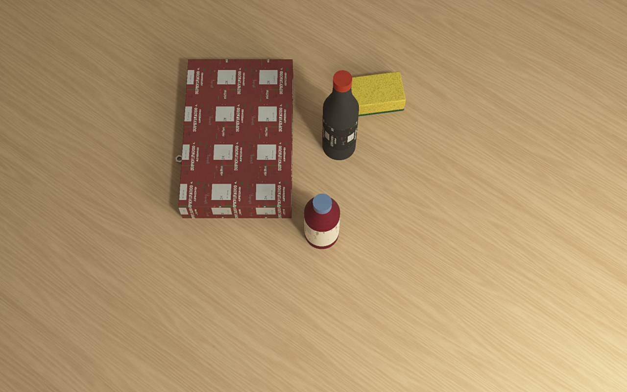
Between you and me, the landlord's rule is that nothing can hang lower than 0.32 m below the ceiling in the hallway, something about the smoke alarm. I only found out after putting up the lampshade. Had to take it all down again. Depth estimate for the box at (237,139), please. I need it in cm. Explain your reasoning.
Physical size ≈ 18.9 cm
Edge pixels: (183, 138), (291, 139)
Size in the image = √((291 − 183)² + (139 − 138)²) = 108 px
Focal length ≈ 900 px
Distance = focal length × physical size ÷ size in the image = 900 × 18.9 ÷ 108 = 157.5 cm
